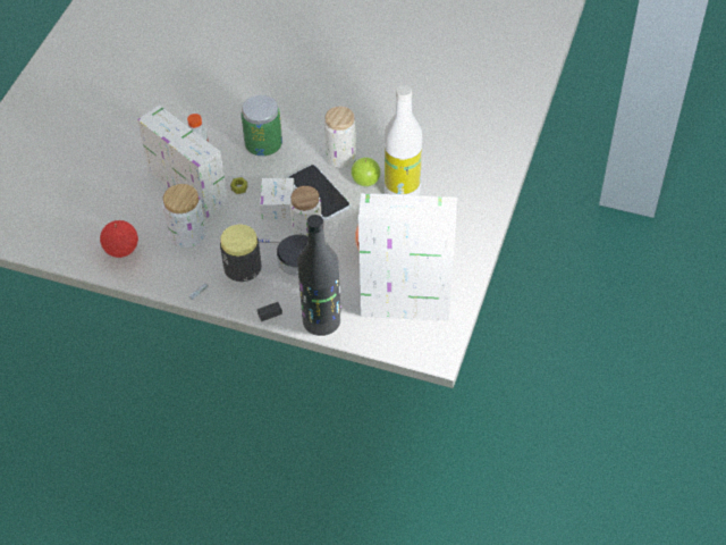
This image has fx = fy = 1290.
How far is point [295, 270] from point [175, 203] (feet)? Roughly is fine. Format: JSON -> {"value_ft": 1}
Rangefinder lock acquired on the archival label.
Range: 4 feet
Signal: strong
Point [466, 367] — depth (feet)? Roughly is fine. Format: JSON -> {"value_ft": 12}
